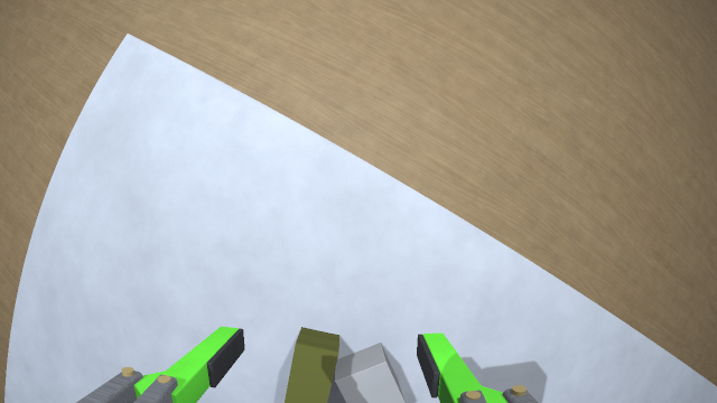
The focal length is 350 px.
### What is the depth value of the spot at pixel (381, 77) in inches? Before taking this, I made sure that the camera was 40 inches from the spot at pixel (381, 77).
40

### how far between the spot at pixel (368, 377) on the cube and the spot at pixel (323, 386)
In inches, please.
1.4

